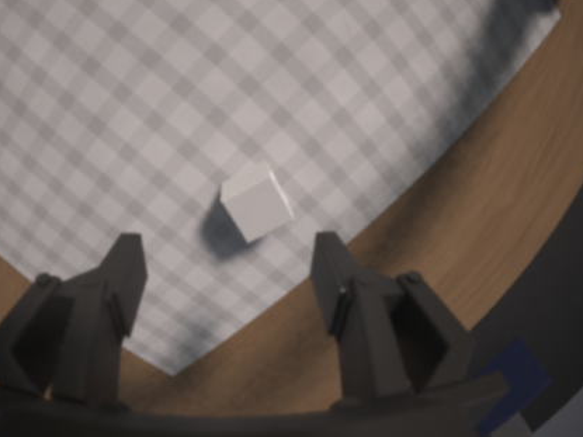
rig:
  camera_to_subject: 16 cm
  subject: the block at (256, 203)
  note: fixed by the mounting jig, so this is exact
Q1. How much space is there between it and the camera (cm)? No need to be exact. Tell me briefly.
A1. Depth: 16 cm.

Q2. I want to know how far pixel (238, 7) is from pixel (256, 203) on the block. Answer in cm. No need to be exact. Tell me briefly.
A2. 10 cm

